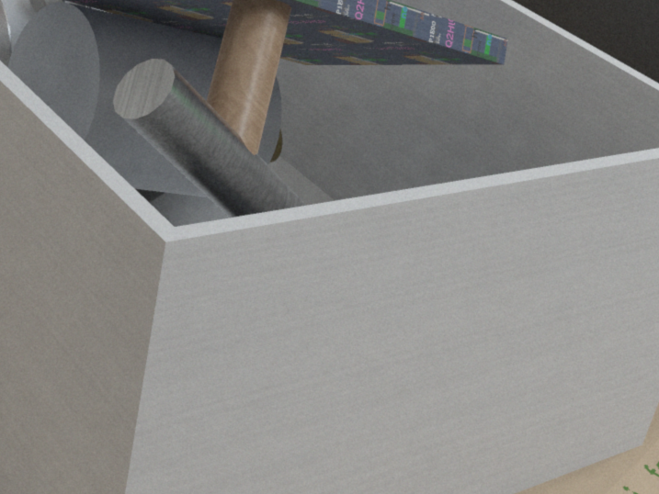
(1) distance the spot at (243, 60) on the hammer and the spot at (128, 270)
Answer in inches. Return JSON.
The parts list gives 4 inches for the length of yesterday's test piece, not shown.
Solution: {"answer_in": 6}
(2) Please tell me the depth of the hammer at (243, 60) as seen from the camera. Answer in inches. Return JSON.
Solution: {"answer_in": 21}
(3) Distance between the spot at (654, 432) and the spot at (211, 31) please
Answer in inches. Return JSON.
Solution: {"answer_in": 12}
